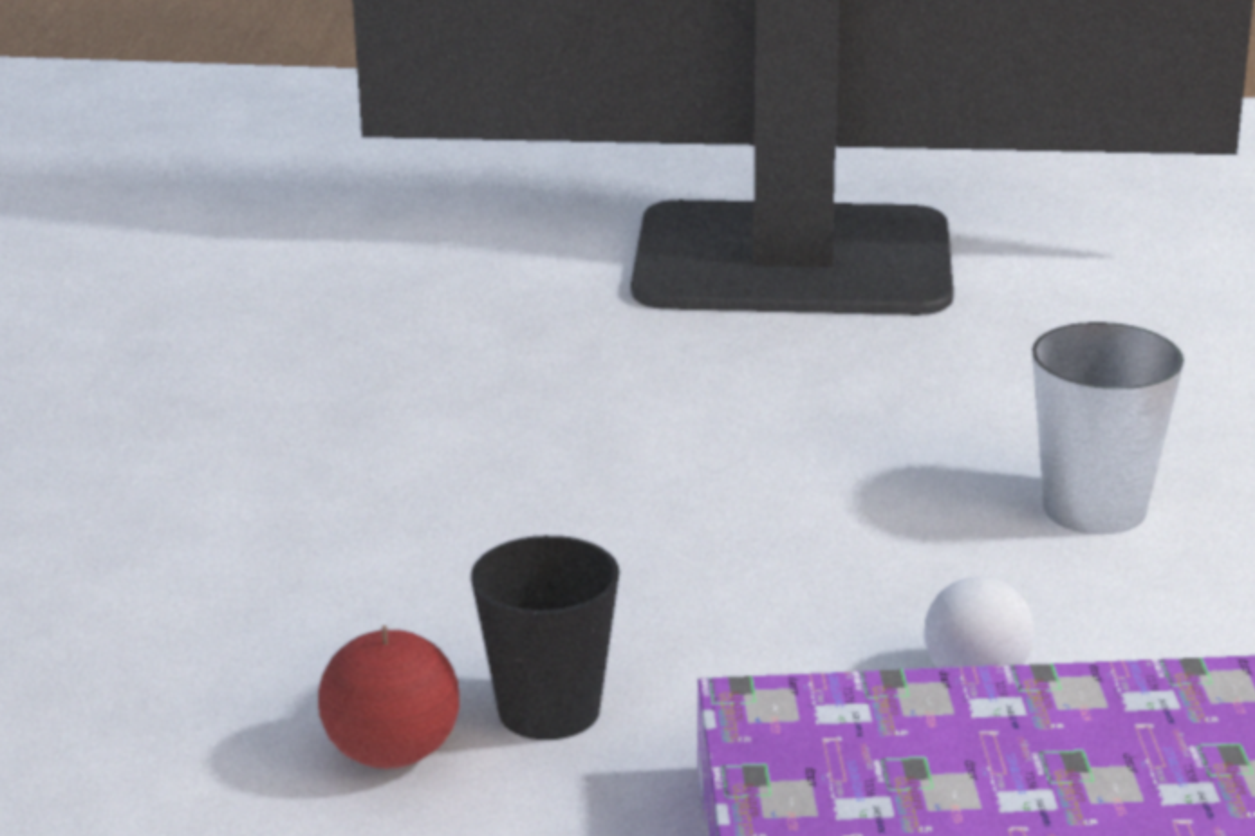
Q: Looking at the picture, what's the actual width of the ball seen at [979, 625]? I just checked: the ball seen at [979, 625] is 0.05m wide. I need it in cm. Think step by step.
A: Actual size ≈ 5.0 cm (as stated)
Answer: 5.0 cm
